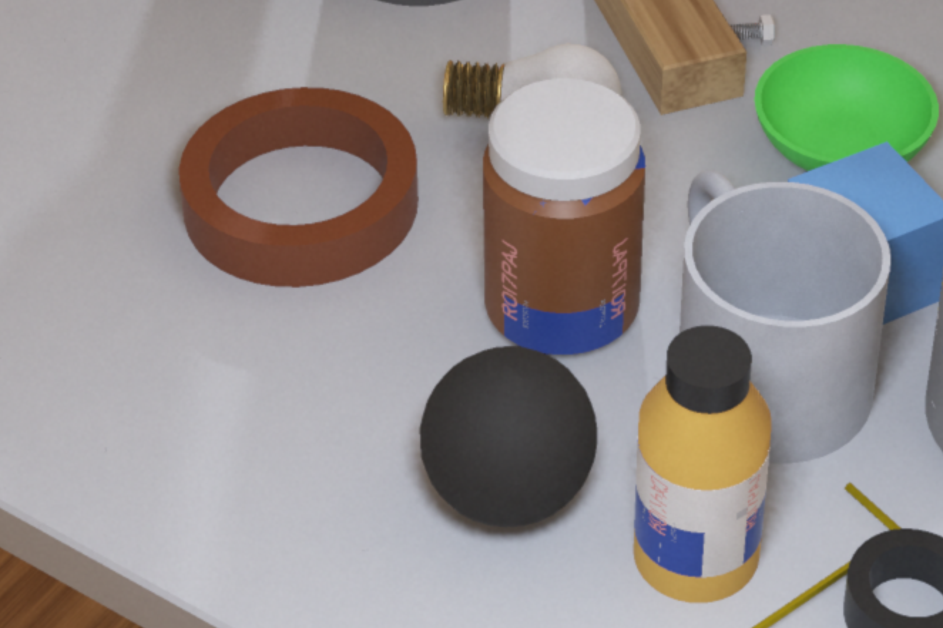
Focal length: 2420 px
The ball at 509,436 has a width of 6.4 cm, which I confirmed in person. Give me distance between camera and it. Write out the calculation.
Real size ~ 6.4 cm (as stated)
Edge pixels: (420, 436), (596, 436)
Apparent size = 596 - 420 = 176 px
Distance from the camera = focal length * real size / apparent size = 2420 * 6.4 / 176 = 88.0 cm
